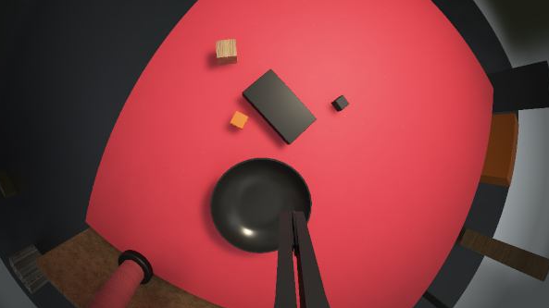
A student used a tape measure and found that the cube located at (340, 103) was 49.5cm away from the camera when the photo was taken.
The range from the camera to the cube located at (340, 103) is 49.5cm.
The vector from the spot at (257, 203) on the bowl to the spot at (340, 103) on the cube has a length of 33.8cm.
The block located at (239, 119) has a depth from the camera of 46.1cm.
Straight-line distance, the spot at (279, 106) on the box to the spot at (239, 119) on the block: 10cm.
